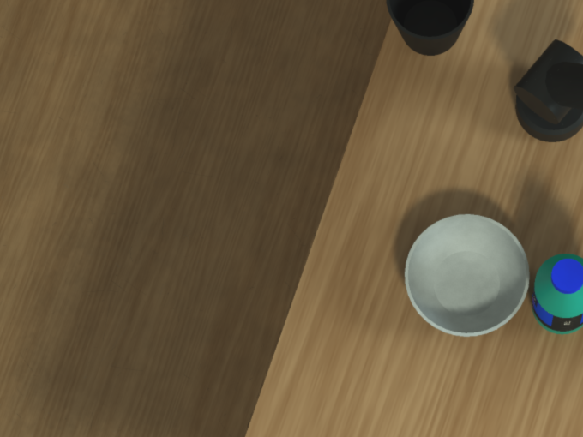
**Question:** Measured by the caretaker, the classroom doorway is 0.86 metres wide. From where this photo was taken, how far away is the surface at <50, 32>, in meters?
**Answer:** 3.51 metres

